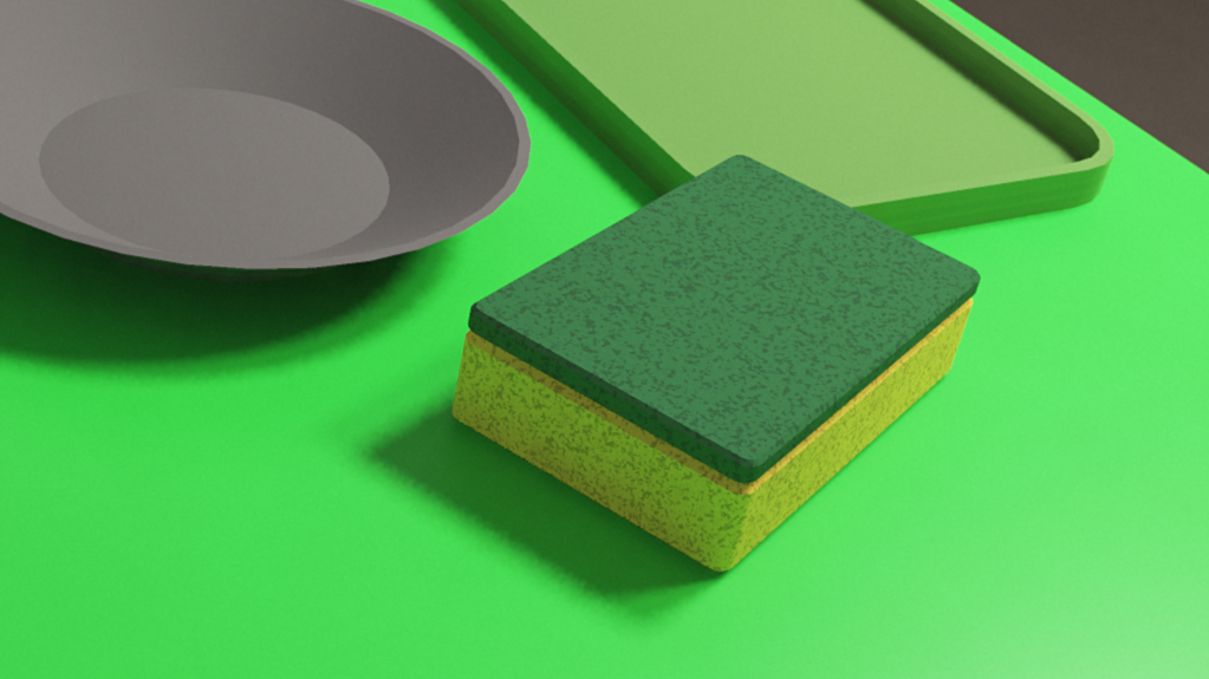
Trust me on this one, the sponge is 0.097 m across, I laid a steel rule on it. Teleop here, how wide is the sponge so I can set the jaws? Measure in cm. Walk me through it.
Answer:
Actual size ≈ 9.7 cm (as stated)
No estimate is needed, so the answer is 9.7 cm.
